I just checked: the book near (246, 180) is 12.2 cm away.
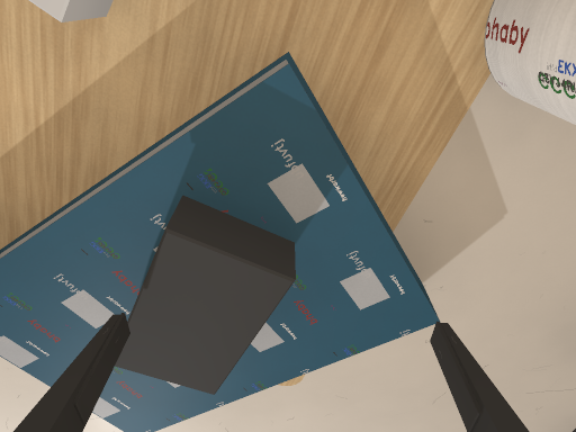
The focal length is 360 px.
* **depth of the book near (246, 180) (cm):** 12.2
